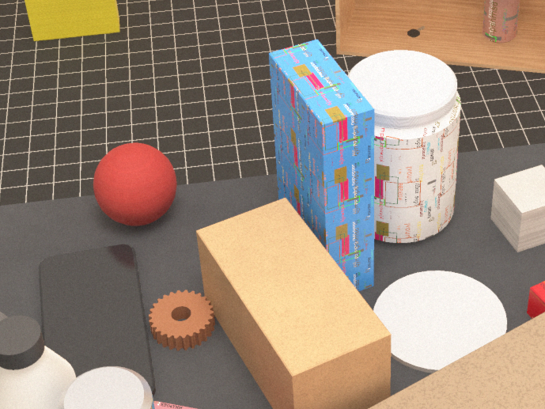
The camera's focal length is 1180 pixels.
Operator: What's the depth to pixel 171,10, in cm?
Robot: 265.6 cm.
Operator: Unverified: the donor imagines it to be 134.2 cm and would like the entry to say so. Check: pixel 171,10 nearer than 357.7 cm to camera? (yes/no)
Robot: Yes.
